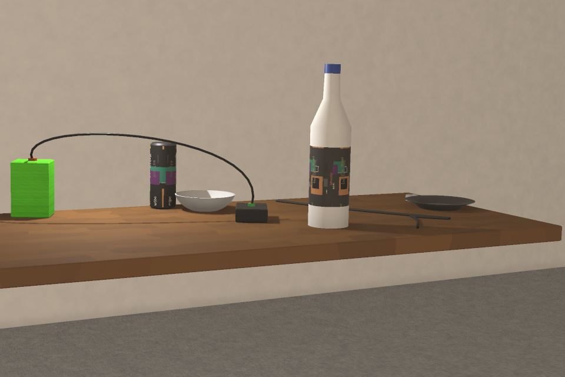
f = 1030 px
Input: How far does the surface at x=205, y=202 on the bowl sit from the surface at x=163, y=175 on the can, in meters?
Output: Roughly 0.11 m.
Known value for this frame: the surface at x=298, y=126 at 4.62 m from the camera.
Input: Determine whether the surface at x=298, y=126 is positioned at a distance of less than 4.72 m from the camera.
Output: Yep.
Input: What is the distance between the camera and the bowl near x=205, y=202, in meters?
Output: Roughly 1.98 m.
